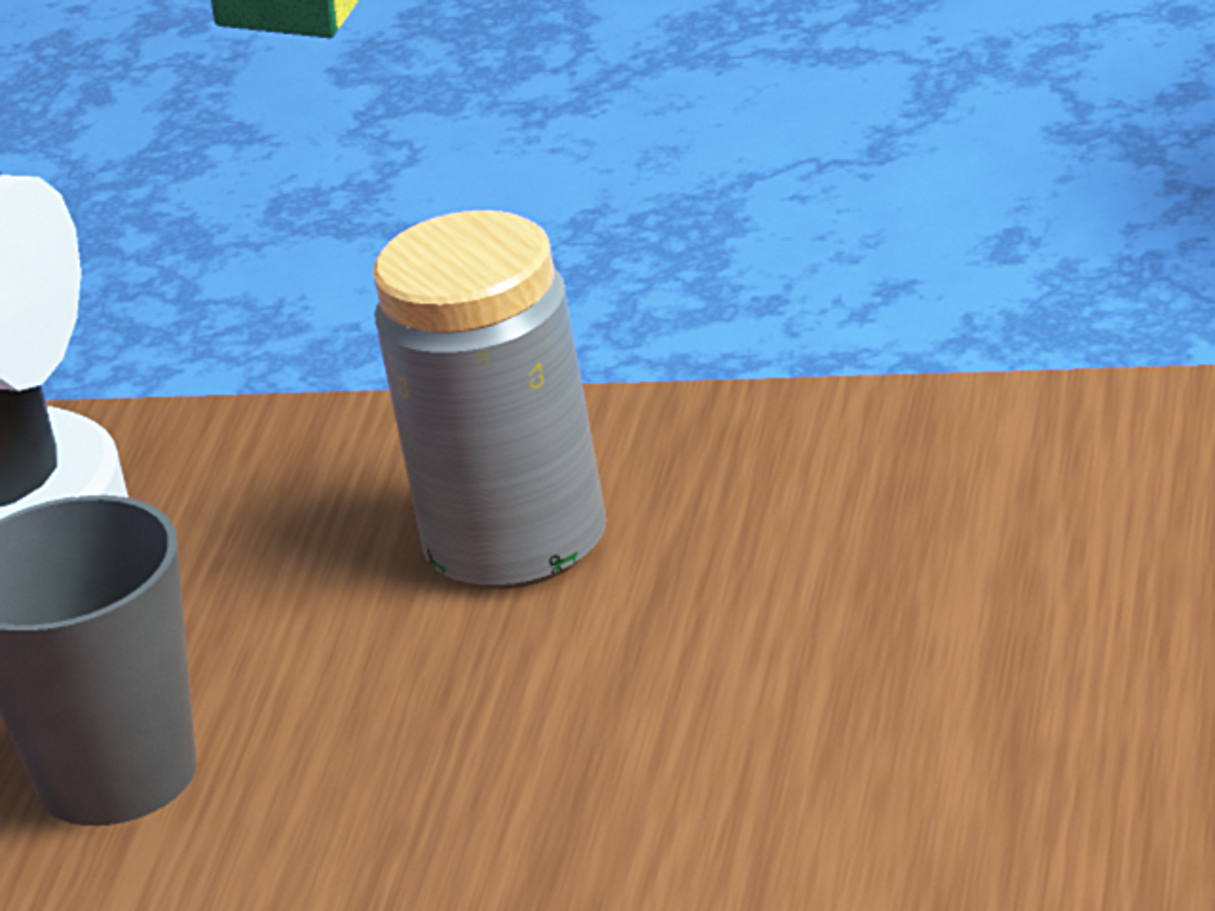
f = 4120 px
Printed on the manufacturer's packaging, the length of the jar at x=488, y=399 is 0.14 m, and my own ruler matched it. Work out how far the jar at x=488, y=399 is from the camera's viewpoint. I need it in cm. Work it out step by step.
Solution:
Real span: about 14.0 cm (your figure)
Endpoints: (451, 216), (528, 583)
Span in pixels = sqrt((528 - 451)^2 + (583 - 216)^2) = 375 px
Distance = focal length * real span / span in pixels = 4120 * 14.0 / 375 = 153.8 cm
